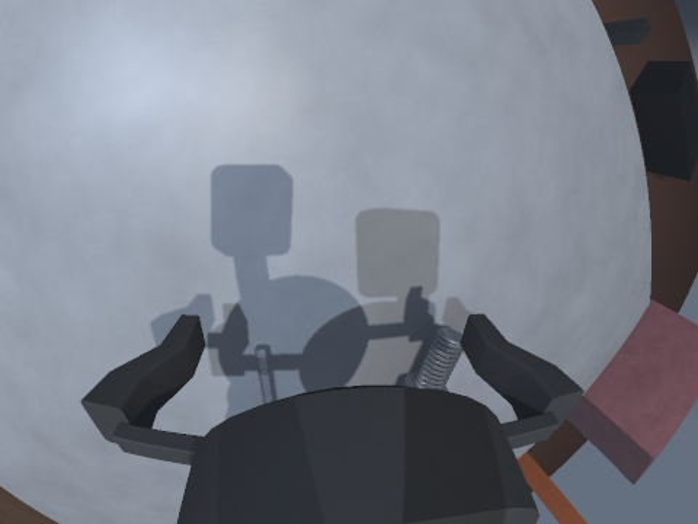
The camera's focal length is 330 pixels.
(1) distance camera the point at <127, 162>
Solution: 11.5 centimetres
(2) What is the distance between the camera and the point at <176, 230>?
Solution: 13.2 centimetres
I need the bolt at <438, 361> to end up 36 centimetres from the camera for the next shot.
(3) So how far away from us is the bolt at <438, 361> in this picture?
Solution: 17.9 centimetres
